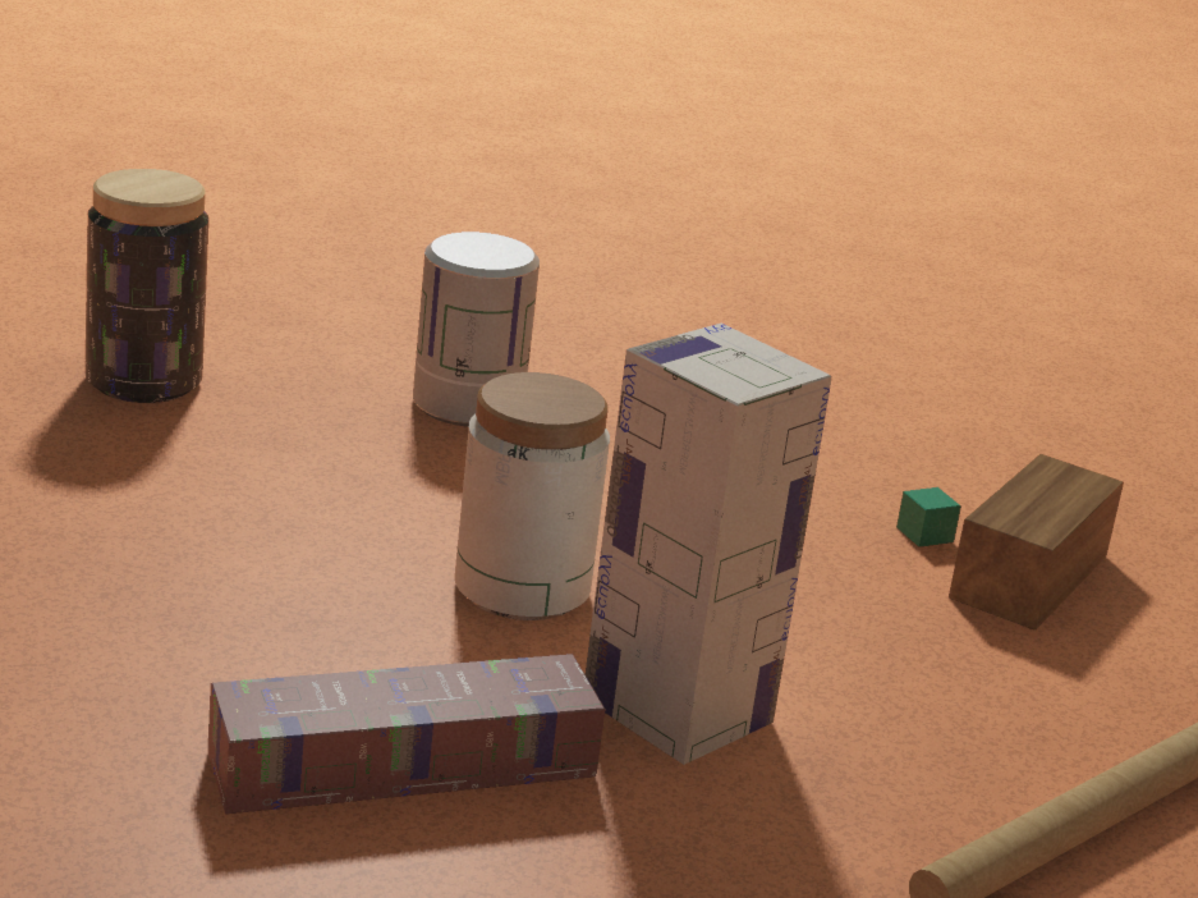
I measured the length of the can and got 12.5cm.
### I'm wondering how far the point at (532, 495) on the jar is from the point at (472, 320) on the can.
about 24.7cm

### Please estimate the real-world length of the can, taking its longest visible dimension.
12.5cm

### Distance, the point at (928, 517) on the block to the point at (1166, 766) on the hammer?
about 27.2cm

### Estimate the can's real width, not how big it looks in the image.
about 7.3cm

